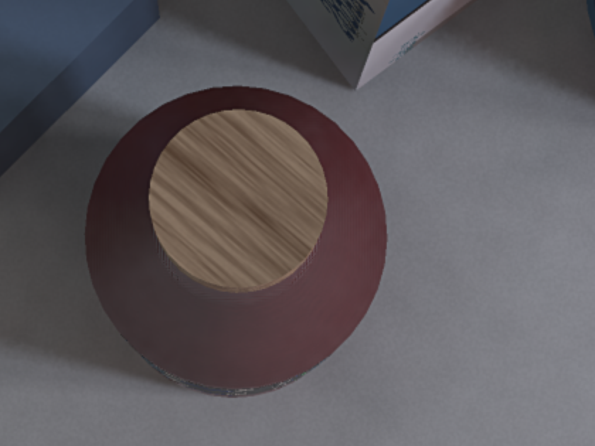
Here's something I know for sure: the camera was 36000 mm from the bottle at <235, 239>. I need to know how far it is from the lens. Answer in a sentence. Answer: That 36000 mm doesn't fit this picture. I'd estimate 510 mm.
